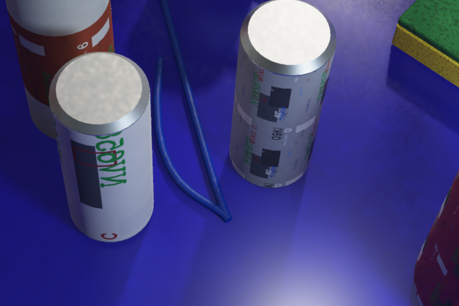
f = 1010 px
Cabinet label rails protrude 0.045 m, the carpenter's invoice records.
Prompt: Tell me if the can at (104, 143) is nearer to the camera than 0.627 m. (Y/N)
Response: Y

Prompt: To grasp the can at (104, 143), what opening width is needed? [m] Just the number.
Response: 0.052

